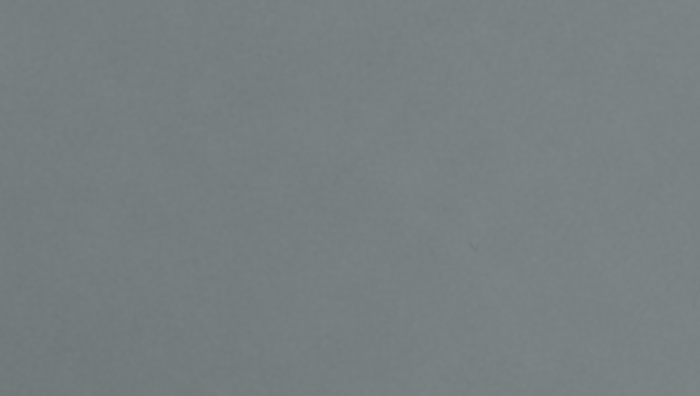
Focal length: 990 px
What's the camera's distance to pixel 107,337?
4.7 inches
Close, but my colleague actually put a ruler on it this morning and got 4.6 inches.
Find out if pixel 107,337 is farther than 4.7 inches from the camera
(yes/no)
No
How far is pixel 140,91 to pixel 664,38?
3.2 inches
